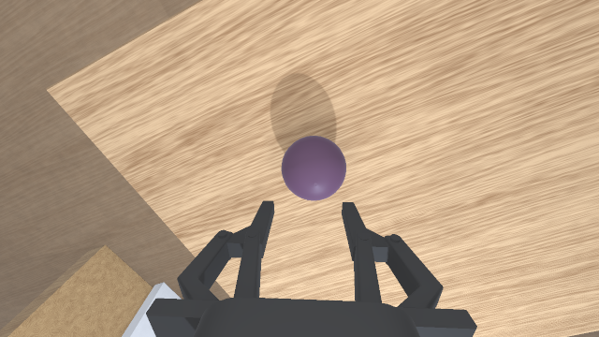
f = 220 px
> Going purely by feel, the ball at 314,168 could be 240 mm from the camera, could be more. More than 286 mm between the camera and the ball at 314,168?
no
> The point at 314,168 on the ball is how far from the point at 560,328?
~608 mm
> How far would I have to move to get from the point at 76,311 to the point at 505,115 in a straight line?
~1850 mm
